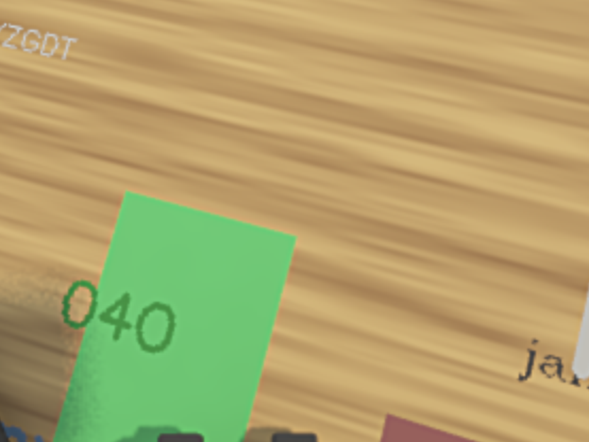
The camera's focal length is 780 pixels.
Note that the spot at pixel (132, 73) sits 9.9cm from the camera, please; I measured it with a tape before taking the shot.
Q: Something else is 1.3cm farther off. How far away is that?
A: 11.2cm
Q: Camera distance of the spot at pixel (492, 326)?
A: 9.2cm
